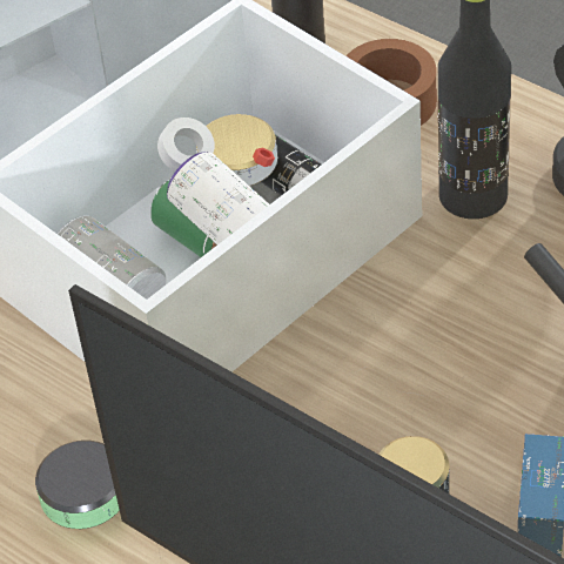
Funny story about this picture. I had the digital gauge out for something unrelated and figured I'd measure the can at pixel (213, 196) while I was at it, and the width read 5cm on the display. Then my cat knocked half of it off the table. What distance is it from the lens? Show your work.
Real size ≈ 5.0 cm (given)
Edge pixels: (191, 221), (234, 174)
Size in pixels = √((234 - 191)² + (221 - 174)²) = 64 px
Focal length ≈ 1880 px
Distance from the camera = focal length · real size / size in pixels = 1880 · 5.0 / 64 = 146.9 cm
